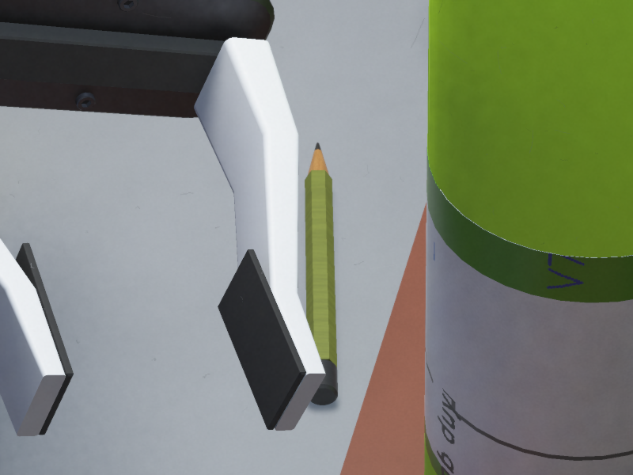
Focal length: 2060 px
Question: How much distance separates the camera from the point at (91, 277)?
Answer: 30.2 inches

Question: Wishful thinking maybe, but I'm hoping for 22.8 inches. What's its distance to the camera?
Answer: 30.2 inches

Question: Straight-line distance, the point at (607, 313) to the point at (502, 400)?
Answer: 1.9 inches

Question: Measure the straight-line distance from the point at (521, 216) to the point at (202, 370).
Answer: 8.7 inches

